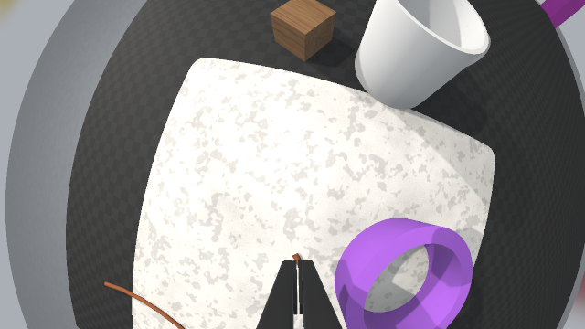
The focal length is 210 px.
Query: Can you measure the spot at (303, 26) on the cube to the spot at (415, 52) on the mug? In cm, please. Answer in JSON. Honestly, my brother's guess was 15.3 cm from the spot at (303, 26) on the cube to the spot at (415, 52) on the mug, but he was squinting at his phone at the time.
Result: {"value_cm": 8.5}
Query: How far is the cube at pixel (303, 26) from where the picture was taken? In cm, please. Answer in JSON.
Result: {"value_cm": 13.8}
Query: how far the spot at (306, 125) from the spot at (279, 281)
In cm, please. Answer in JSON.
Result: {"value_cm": 11.6}
